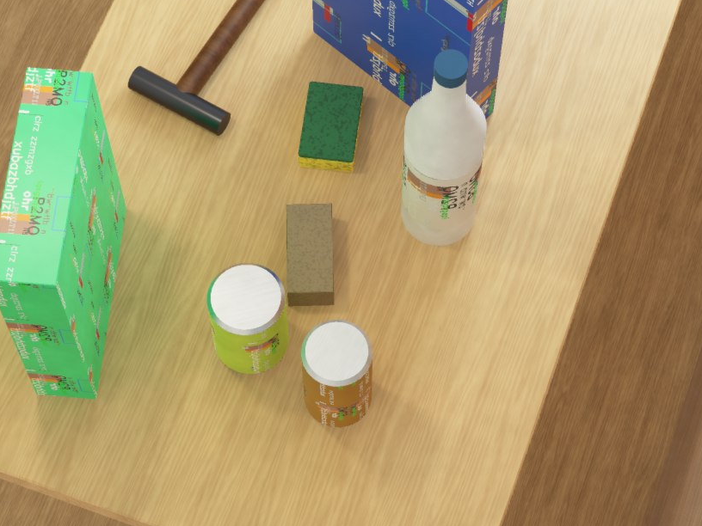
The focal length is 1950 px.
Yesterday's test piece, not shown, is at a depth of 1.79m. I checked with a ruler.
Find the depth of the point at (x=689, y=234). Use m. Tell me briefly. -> Around 2.91m.
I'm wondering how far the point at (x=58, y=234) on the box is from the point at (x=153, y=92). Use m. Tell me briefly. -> About 0.38m, straight-line.
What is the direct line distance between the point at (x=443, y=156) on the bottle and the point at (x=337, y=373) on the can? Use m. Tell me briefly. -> Around 0.22m.
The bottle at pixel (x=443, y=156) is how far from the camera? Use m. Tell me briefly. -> Somewhere near 1.8m.
